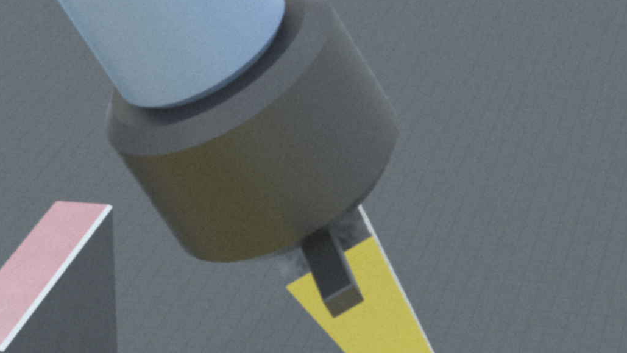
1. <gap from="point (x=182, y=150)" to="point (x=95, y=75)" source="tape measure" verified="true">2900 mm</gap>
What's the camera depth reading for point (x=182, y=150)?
464 mm
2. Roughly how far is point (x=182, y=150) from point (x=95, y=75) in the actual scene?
2900 mm
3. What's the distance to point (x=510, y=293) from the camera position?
2683 mm
